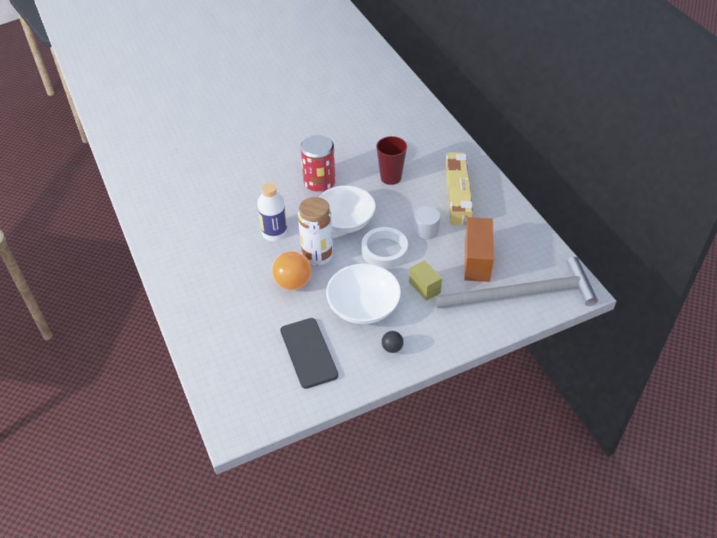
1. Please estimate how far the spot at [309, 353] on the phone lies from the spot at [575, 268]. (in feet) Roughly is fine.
2ft
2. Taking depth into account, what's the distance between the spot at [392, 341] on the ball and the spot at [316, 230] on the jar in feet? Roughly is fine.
1ft
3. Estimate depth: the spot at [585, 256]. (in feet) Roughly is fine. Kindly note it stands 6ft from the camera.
6ft
